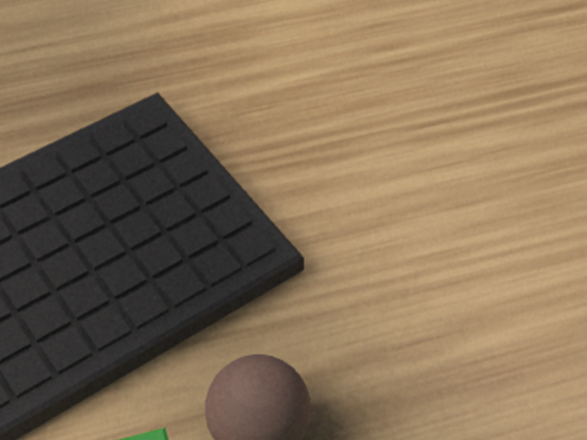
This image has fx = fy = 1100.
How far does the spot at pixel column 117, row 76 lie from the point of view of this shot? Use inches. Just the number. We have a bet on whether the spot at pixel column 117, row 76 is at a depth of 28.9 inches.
23.5
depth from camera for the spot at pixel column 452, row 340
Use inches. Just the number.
19.6
